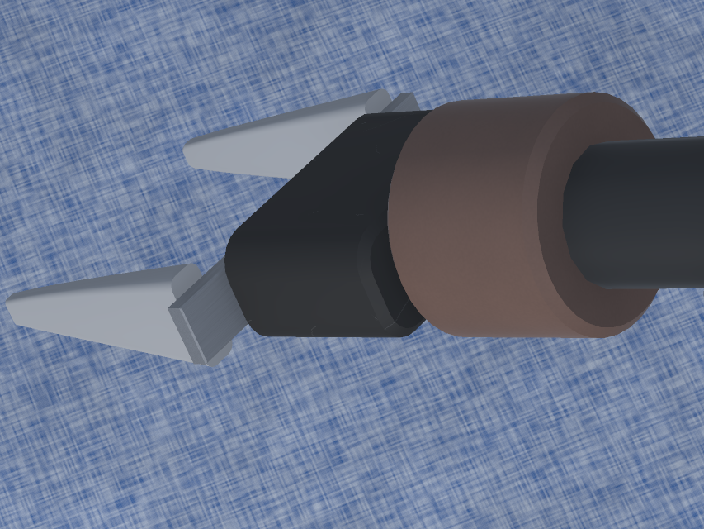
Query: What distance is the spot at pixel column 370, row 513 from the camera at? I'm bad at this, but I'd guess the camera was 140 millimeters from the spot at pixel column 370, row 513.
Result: About 1280 millimeters
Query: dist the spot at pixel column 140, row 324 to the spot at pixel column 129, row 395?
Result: About 380 millimeters
